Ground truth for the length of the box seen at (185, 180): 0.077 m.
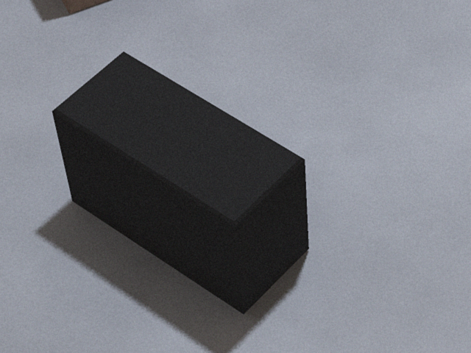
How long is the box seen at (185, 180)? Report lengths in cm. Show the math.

Real size ≈ 7.7 cm (as stated)
Answer: 7.7 cm
